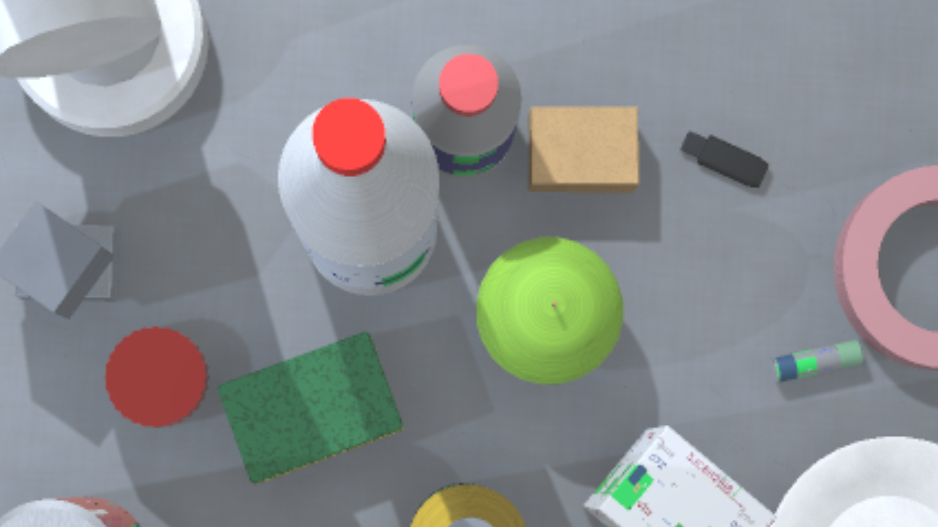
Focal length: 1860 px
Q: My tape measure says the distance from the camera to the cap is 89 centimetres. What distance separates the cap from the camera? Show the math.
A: Distance from the camera ≈ 89.0 cm (from the question)
There's nothing to calculate: the depth is 89.0 cm.
